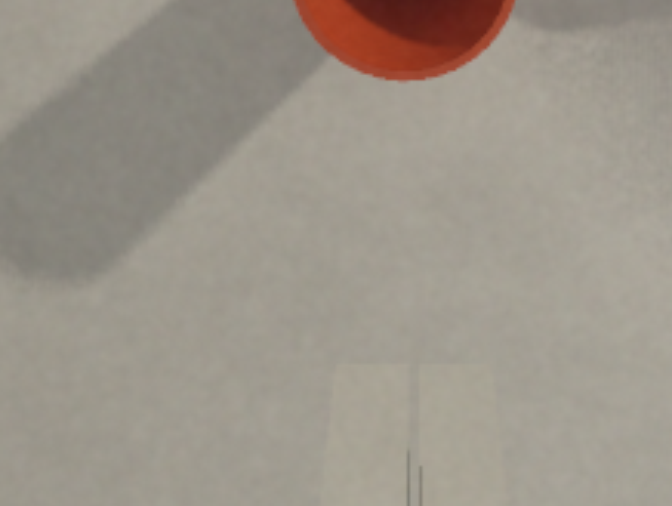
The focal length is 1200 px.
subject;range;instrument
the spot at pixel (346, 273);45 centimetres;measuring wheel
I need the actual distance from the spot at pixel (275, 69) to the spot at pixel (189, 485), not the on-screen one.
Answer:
18.6 centimetres
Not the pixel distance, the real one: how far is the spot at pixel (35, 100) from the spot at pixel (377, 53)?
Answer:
16.3 centimetres
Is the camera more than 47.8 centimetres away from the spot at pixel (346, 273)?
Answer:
no
